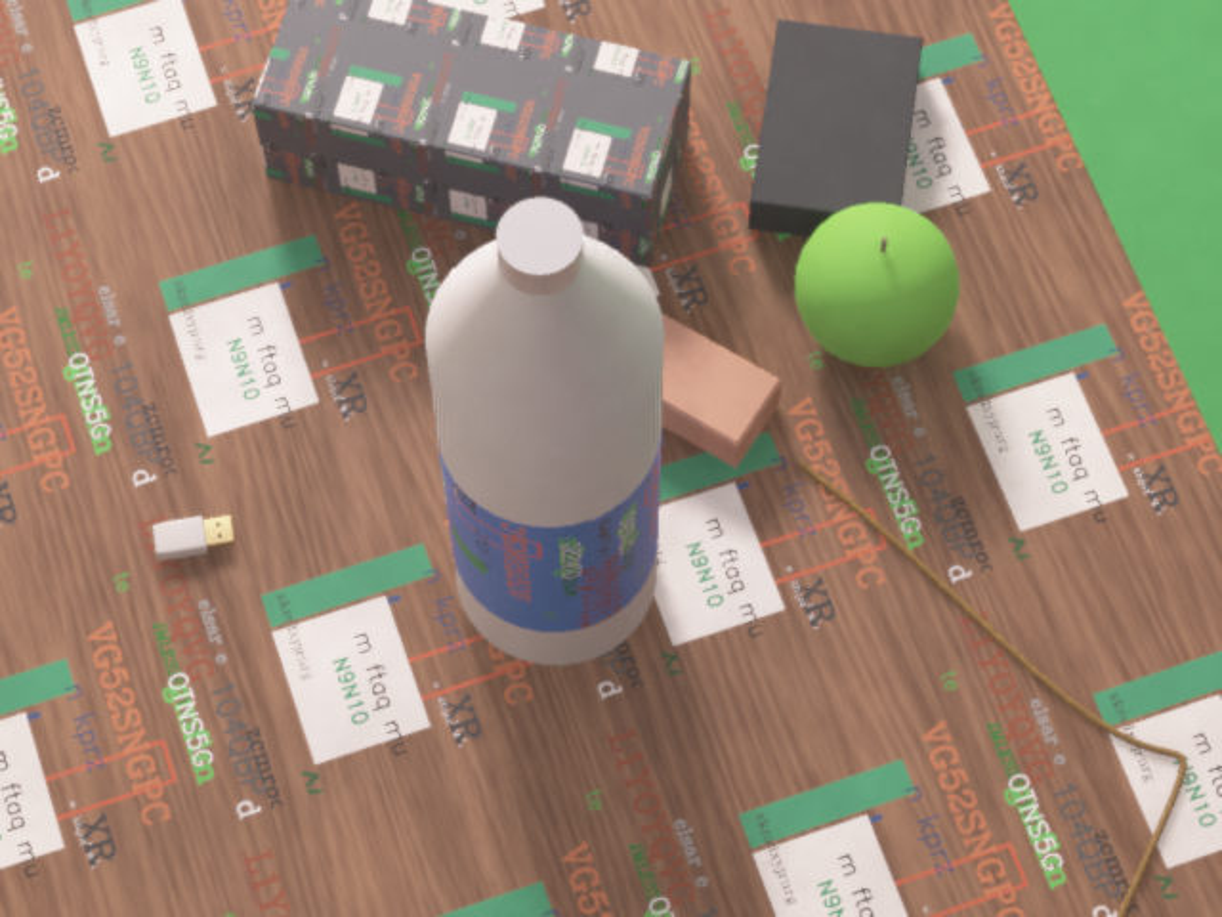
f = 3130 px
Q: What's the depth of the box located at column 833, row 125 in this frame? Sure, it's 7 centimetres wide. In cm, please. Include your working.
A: True span ≈ 7.0 cm (given)
Opposite edges: (762, 123), (908, 142)
Span in the image = sqrt((908 - 762)^2 + (142 - 123)^2) = 147 px
Depth = focal length * true span / span in the image = 3130 * 7.0 / 147 = 149.0 cm
